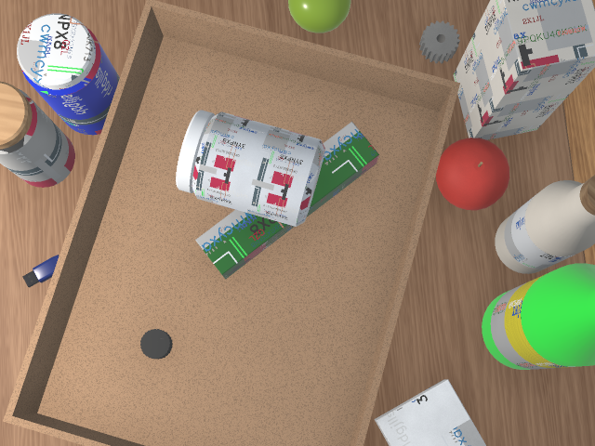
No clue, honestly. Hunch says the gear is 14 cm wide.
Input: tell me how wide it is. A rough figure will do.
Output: 4 cm
